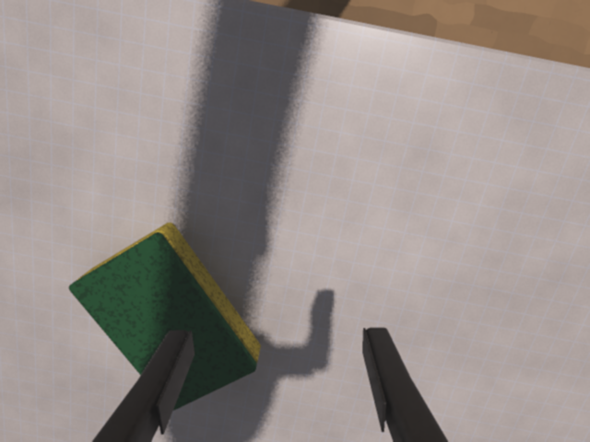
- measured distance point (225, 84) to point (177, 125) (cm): 3.7
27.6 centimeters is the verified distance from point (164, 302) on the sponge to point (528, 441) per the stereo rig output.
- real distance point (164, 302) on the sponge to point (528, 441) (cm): 27.6
